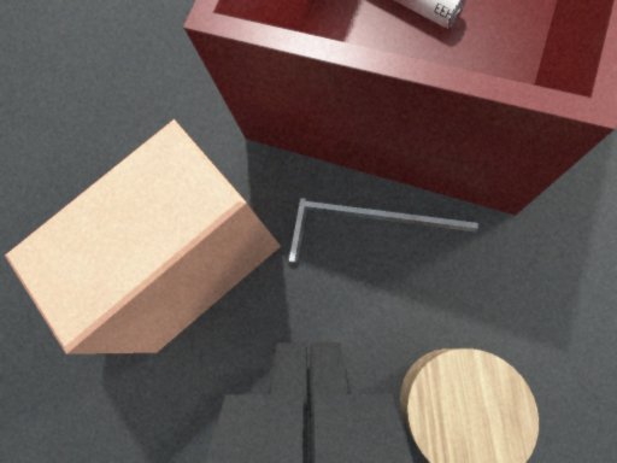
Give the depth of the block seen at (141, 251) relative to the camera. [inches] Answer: 4.9 inches
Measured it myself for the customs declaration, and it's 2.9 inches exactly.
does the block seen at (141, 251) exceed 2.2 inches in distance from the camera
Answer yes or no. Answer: yes
